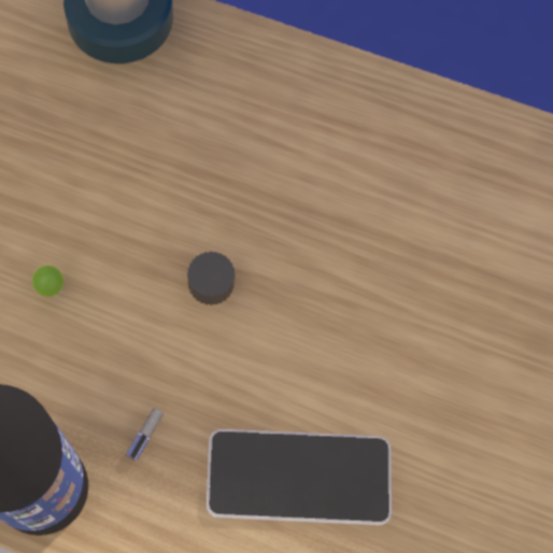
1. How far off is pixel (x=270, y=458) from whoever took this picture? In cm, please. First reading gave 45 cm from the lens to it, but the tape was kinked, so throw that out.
78.1 cm
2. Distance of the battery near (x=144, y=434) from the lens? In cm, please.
77.9 cm
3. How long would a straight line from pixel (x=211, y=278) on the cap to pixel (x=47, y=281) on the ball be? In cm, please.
13.5 cm
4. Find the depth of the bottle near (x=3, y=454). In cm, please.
55.3 cm
